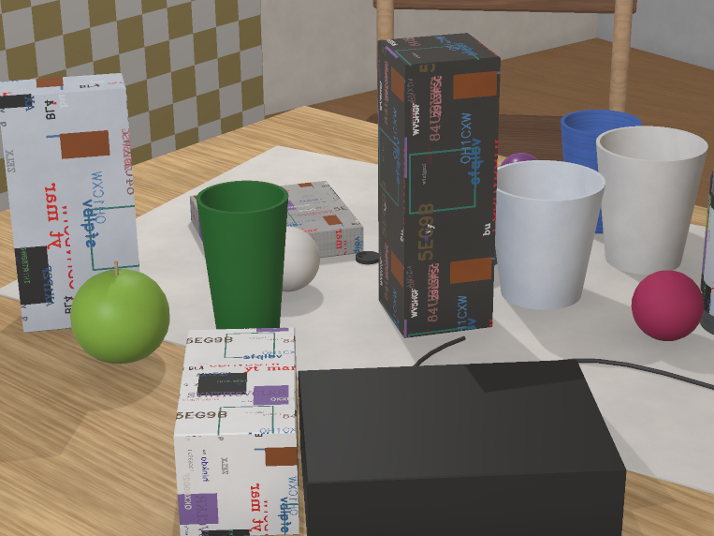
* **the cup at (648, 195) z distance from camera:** 1.19 m
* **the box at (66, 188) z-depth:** 1.1 m
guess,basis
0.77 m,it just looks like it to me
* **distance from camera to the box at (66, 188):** 1.1 m
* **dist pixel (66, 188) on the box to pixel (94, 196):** 0.02 m
